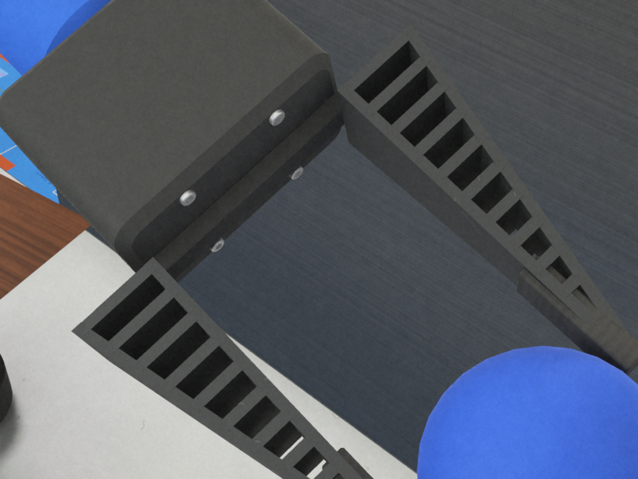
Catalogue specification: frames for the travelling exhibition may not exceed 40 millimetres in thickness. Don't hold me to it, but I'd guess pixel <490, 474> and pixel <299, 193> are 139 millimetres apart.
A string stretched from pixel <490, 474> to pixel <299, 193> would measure 847 millimetres.
